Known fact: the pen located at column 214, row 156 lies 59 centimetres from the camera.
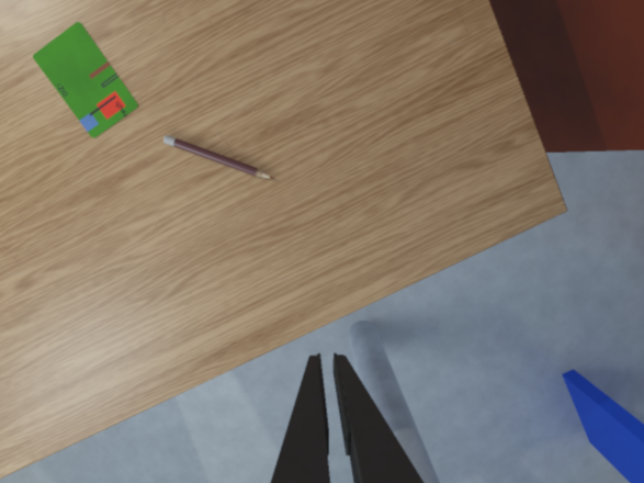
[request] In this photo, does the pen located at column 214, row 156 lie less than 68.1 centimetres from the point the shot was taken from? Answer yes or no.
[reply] yes
